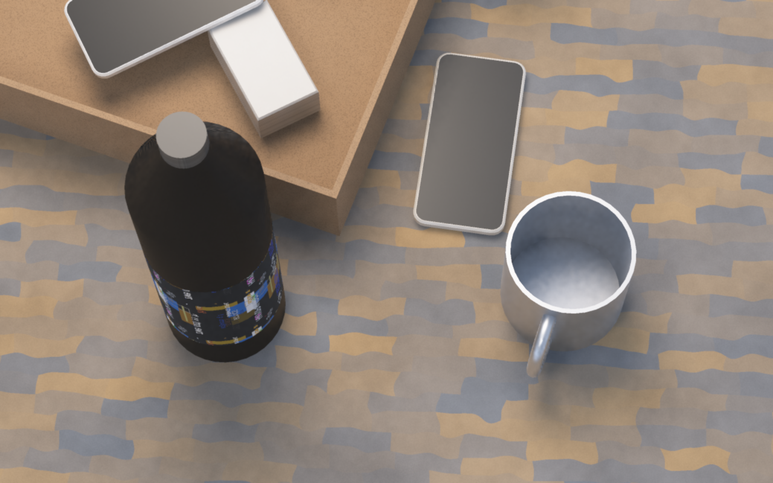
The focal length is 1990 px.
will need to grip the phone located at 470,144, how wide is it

0.07 meters

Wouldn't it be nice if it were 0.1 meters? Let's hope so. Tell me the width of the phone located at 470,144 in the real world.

0.07 meters

